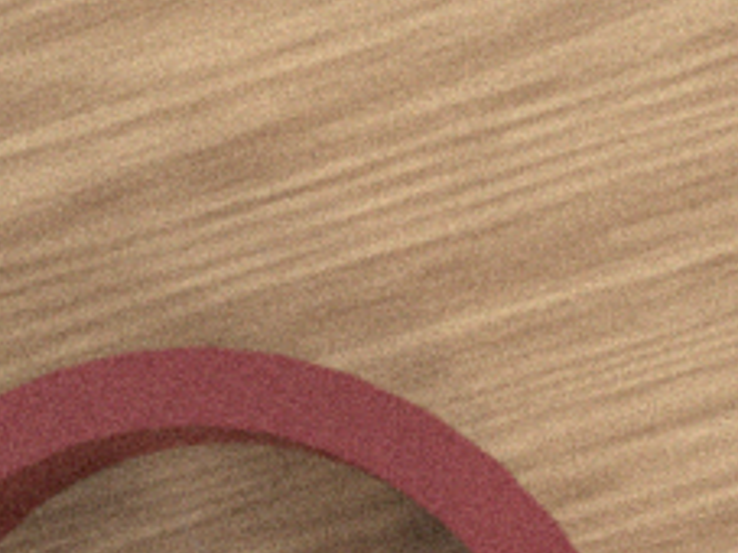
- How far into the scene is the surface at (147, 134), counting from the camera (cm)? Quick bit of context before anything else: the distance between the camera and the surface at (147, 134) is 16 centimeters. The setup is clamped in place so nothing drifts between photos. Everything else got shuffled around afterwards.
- 16 centimeters
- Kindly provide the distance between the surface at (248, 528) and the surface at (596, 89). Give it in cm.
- 5 centimeters
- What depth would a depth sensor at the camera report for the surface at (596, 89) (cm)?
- 16 centimeters
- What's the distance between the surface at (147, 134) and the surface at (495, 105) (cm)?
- 3 centimeters
